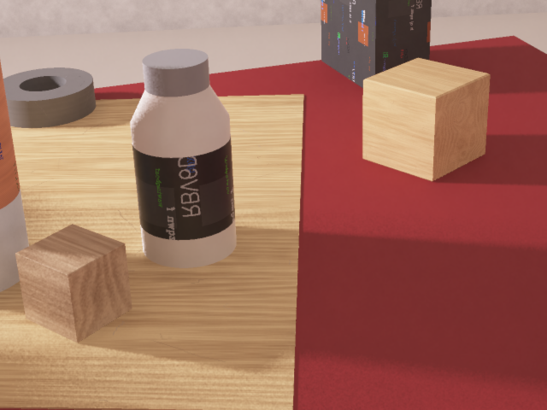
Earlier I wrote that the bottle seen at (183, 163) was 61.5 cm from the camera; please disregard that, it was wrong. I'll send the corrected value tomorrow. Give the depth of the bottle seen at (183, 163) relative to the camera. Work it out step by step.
Actual size: about 10.3 cm
Edges: (175, 48), (189, 268)
Apparent size = sqrt((189 - 175)^2 + (268 - 48)^2) = 220 px
Focal length: about 1010 px
Depth = focal length * actual size / apparent size = 1010 * 10.3 / 220 = 47.3 cm
